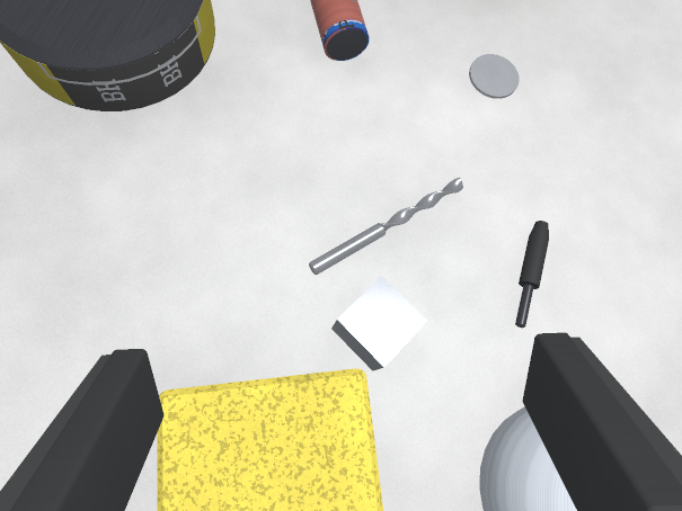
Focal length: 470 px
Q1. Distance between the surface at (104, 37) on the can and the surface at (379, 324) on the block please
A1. I get 143 mm.

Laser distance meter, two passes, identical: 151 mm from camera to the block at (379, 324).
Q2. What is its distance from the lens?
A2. 151 mm from the camera.

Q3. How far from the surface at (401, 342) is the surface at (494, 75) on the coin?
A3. Straight line: 134 mm.

